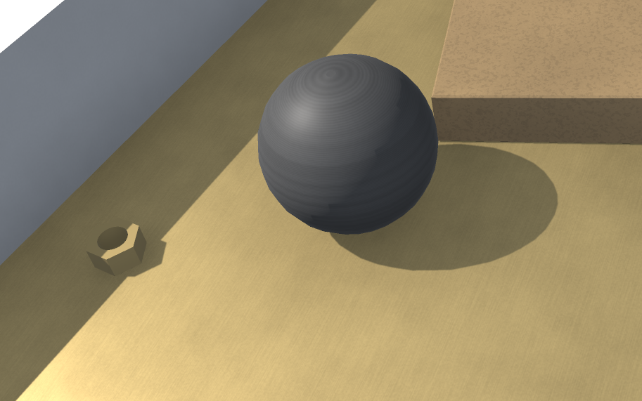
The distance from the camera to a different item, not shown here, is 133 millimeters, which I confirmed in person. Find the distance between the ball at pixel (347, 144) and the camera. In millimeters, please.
Roughly 334 millimeters.

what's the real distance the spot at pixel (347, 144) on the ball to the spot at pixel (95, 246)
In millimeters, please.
Roughly 117 millimeters.

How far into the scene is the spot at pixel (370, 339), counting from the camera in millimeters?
Roughly 344 millimeters.

